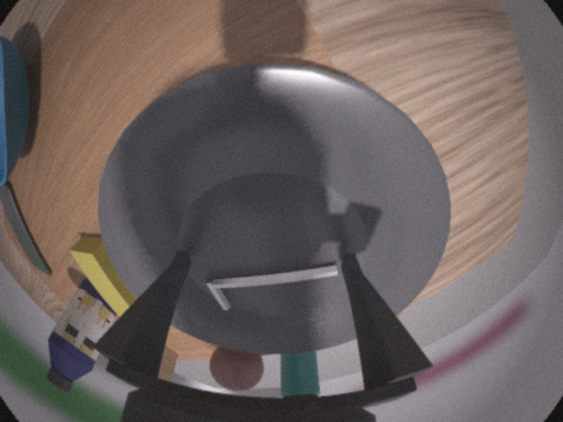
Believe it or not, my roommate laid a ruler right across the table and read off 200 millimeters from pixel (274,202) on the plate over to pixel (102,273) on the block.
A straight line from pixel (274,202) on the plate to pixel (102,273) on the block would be 200 millimeters long.
